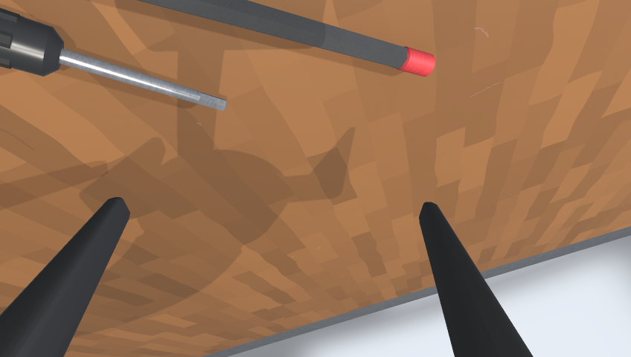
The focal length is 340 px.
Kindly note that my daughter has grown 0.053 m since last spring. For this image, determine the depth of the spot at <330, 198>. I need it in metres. 0.216 m
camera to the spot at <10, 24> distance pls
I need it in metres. 0.09 m
